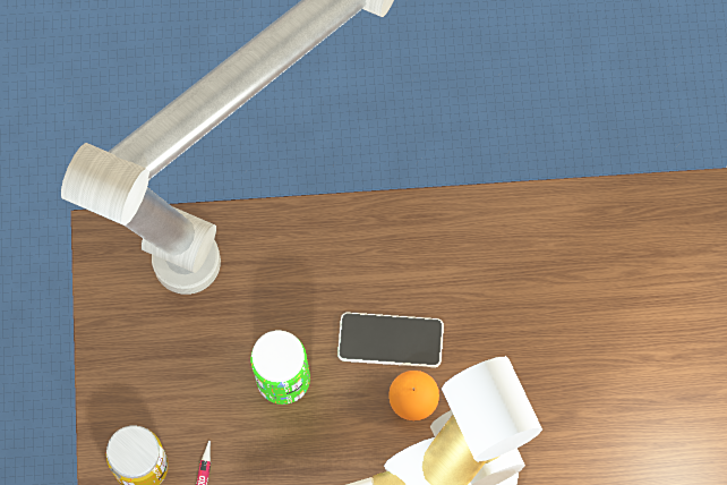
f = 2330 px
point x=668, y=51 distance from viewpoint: 4.31 m
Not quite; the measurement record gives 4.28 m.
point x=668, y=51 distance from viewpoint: 4.28 m
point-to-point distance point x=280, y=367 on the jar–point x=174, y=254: 0.21 m
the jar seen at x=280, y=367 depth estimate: 3.16 m
